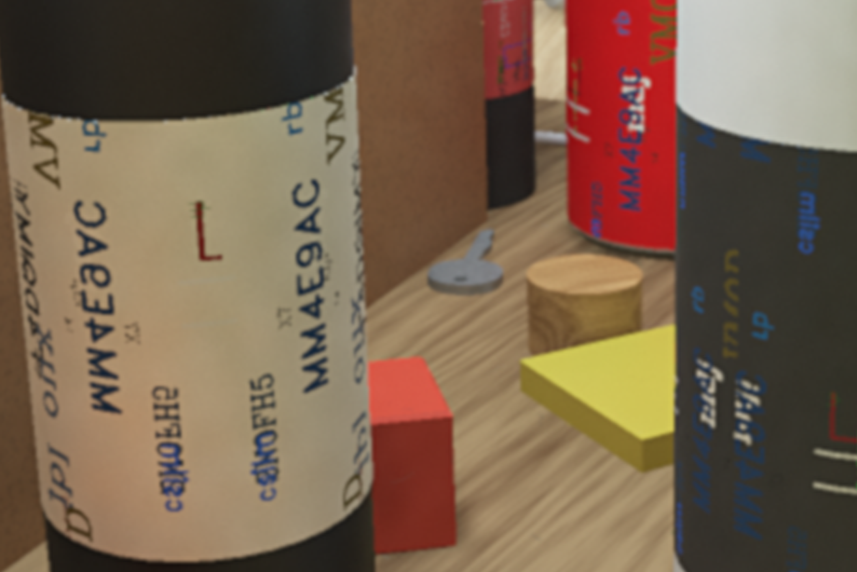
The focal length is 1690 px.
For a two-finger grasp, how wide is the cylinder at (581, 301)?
1.2 inches
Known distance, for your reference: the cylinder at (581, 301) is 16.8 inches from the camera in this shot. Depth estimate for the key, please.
19.6 inches
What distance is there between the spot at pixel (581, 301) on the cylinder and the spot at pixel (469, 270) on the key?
2.9 inches
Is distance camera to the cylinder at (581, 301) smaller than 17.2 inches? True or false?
true
